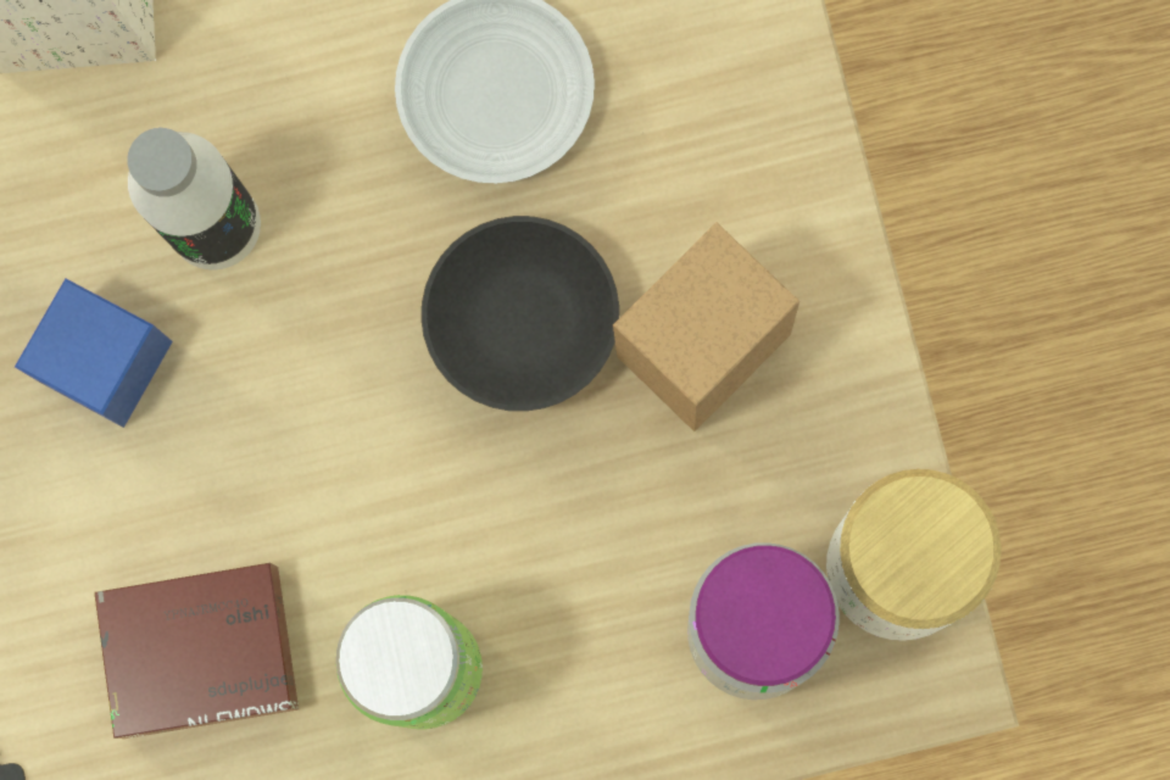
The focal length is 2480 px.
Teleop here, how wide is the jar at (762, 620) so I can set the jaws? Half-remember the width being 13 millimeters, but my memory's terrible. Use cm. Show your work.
Depth ≈ 110.3 cm
Edge pixels: (689, 620), (839, 620)
Size in pixels = 839 − 689 = 150 px
True size = depth × size in pixels / focal length = 110.3 × 150 / 2480 = 6.7 cm
